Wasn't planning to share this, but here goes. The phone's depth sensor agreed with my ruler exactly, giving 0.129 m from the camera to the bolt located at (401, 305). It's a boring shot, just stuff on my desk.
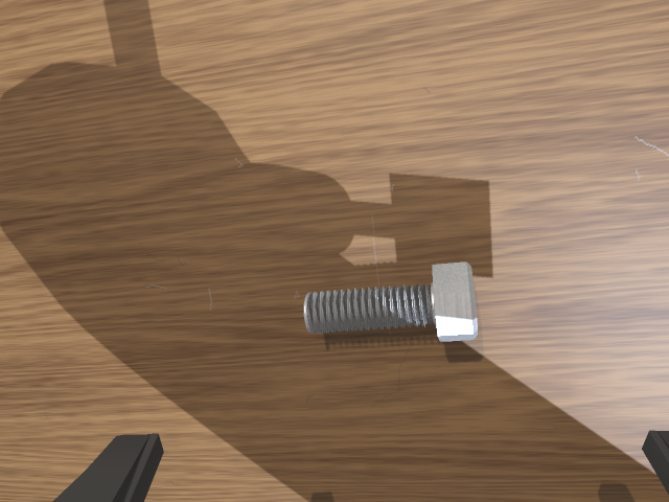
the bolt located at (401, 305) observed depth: 0.129 m
